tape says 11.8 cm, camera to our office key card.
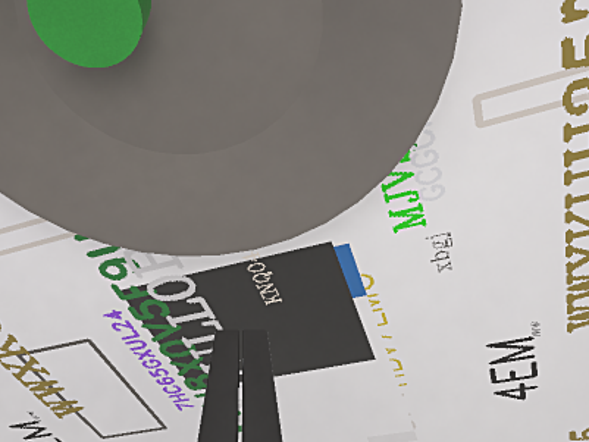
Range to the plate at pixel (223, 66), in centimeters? 18.5 cm
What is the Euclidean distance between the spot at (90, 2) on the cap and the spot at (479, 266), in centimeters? 18.4 cm
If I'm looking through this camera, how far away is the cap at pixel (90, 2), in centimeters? 15.5 cm
